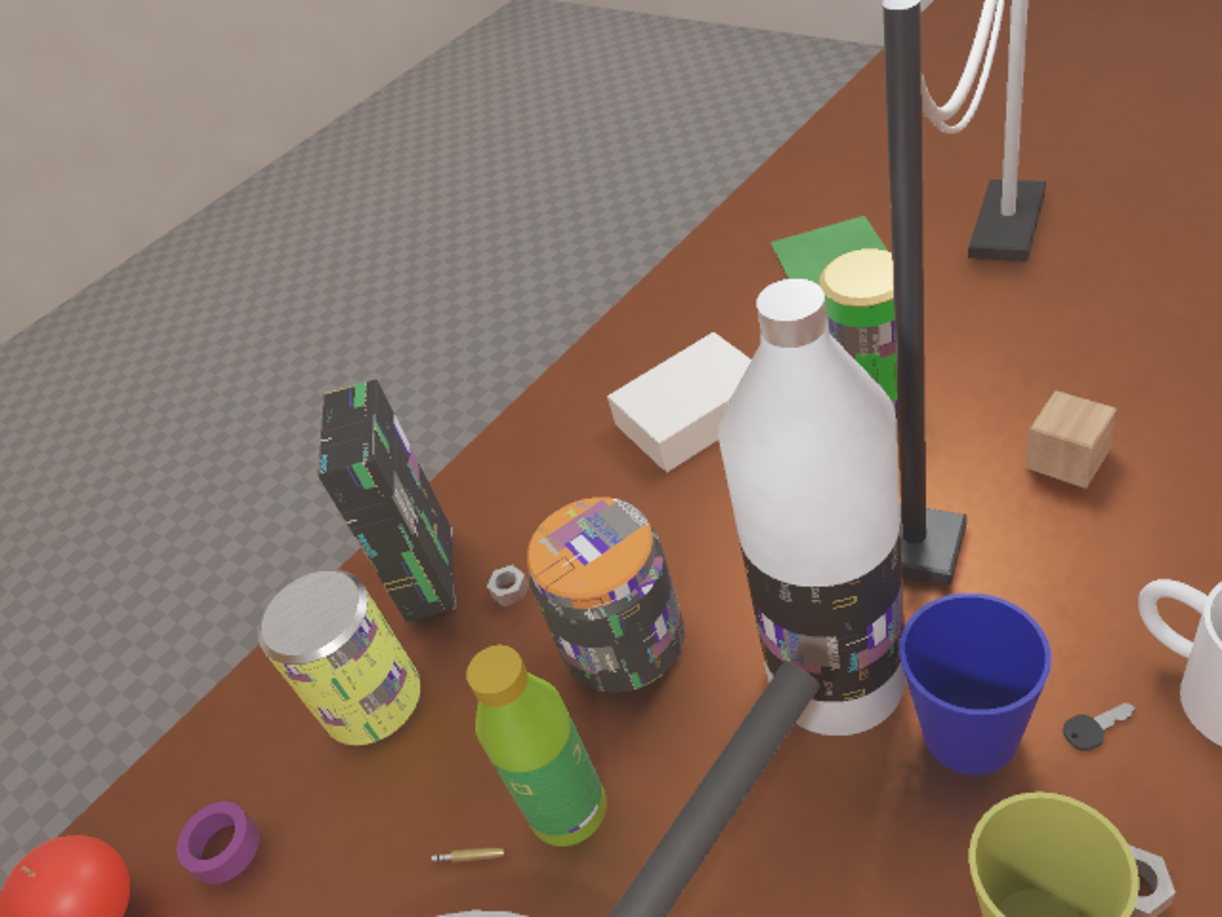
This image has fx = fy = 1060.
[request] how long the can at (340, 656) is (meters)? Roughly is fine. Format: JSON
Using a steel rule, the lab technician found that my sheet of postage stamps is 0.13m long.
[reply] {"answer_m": 0.13}
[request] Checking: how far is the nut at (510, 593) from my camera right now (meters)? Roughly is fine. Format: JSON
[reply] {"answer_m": 0.78}
